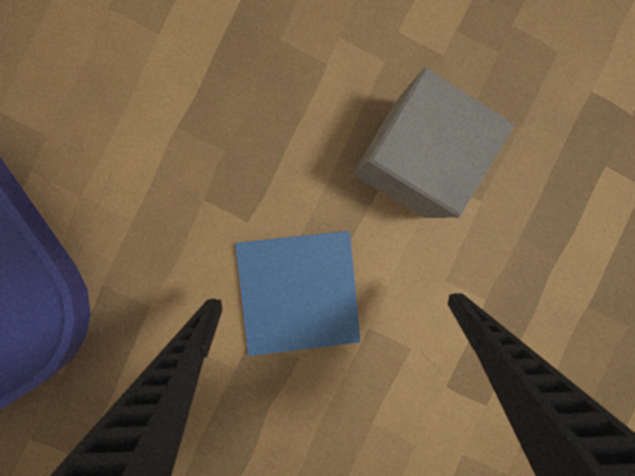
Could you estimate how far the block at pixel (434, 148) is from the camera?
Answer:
14.3 centimetres.
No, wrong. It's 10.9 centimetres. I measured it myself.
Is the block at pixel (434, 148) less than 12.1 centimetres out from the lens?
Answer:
Yes.
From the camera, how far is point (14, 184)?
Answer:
13.1 centimetres.
